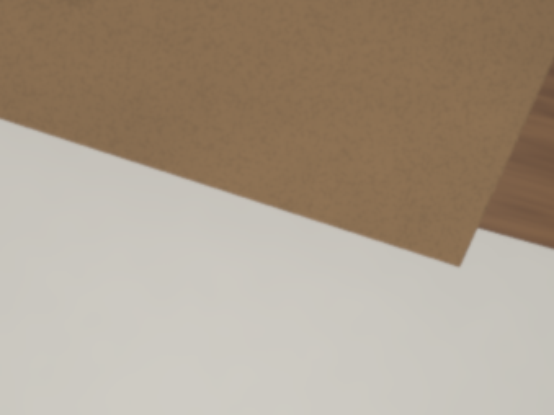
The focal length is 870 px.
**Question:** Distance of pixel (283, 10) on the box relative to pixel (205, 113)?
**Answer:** 2.5 centimetres

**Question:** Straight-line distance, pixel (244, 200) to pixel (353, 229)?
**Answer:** 6.7 centimetres

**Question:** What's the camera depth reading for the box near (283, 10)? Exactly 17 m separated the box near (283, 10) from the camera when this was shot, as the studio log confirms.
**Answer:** That 17 m doesn't fit this picture. I'd estimate 17.1 centimetres.

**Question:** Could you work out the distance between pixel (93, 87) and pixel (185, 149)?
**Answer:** 2.2 centimetres

